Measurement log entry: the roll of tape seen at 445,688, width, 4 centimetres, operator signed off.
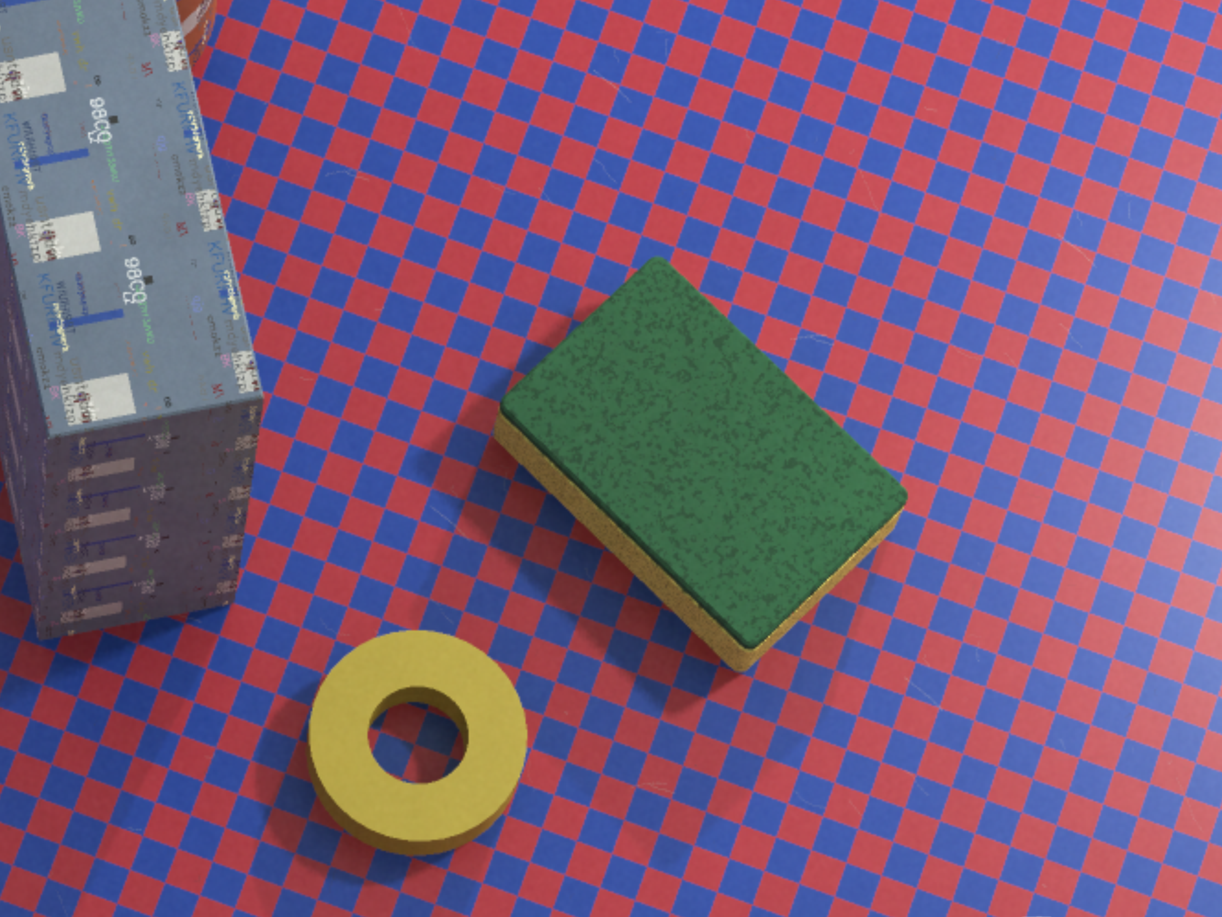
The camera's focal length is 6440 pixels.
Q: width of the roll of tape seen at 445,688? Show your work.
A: Actual span ≈ 4.0 cm (from the question)
There's nothing to calculate: the width is 4.0 cm.
